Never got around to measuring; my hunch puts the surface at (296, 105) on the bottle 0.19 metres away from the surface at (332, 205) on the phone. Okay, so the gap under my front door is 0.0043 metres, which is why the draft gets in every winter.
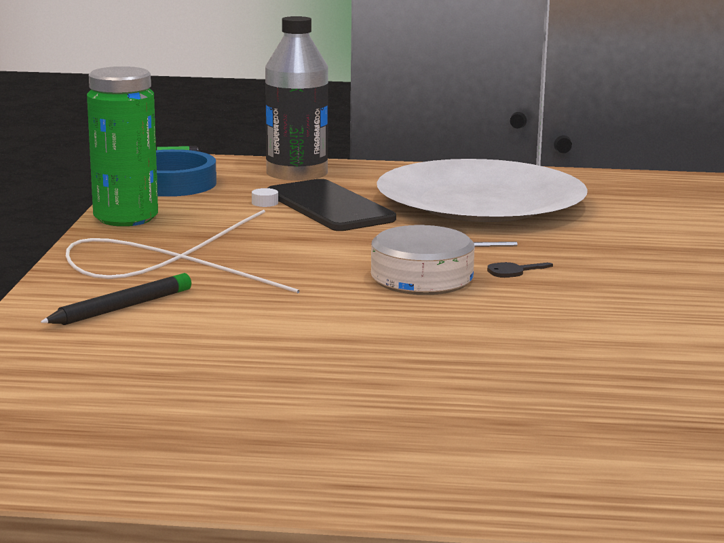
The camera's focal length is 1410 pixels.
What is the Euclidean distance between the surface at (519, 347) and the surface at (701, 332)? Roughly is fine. 0.15 metres.
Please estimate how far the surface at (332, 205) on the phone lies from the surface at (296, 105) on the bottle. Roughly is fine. 0.14 metres.
